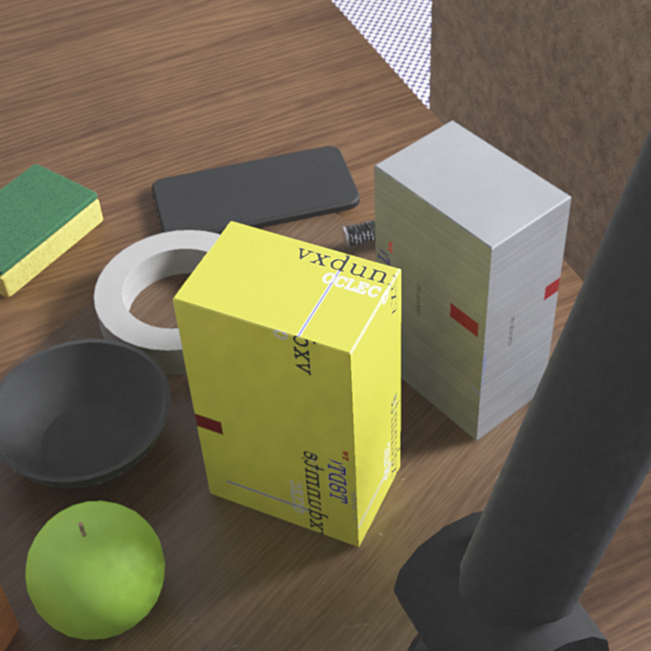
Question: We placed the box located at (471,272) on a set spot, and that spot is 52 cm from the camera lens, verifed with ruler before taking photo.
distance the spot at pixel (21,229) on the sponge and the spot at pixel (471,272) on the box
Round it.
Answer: It comes to 29 cm.

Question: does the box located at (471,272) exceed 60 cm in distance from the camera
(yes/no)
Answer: No.

